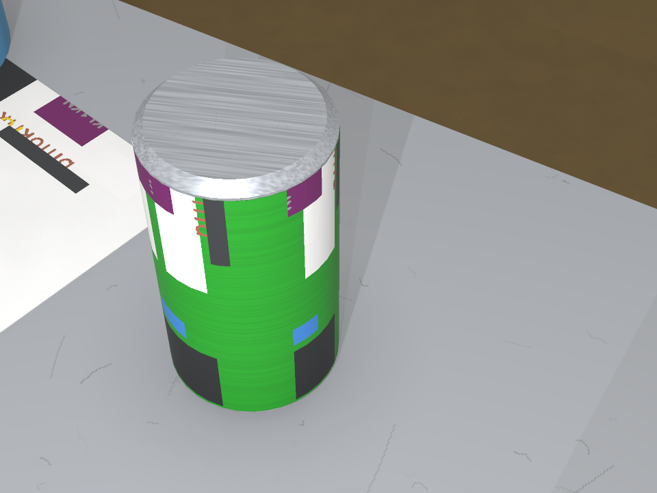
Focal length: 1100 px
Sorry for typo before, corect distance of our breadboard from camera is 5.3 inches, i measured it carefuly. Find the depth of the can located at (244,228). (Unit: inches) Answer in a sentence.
The camera is separated from the can located at (244,228) by 13.3 inches.
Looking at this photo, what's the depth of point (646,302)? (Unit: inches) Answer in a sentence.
The camera depth at point (646,302) is 17.8 inches.
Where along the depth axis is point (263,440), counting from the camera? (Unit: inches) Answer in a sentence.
The range from the camera to point (263,440) is 16.1 inches.
